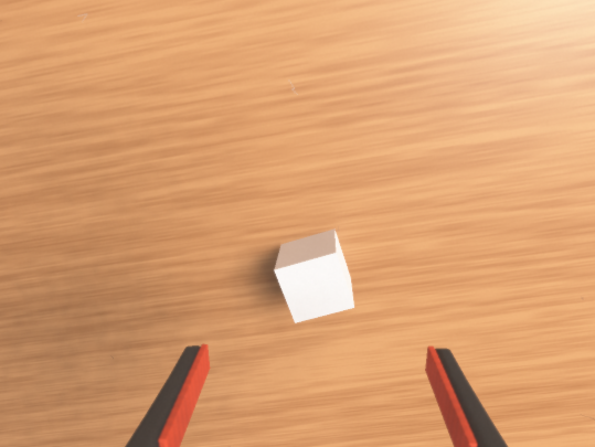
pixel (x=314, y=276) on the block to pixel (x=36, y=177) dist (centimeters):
12.4
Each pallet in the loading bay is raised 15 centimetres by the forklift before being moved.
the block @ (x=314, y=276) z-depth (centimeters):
14.8
